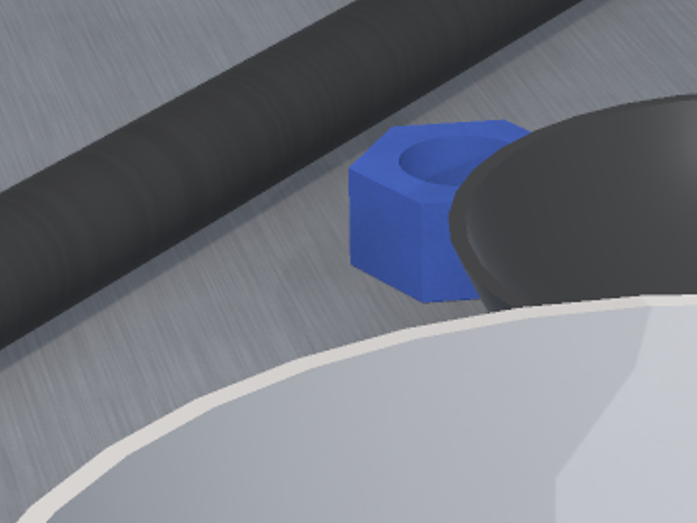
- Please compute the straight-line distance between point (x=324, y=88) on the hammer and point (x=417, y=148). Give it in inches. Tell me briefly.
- Looks like 1.4 in.
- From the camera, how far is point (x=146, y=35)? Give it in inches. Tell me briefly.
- I'd estimate 29.4 in.
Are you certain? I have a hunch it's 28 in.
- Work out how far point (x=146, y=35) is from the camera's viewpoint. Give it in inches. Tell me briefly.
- 29.4 in, roughly.
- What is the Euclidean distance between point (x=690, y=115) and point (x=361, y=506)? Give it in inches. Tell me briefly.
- About 9.4 in.
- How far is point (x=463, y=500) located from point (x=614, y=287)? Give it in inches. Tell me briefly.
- I'd say 8.1 in.
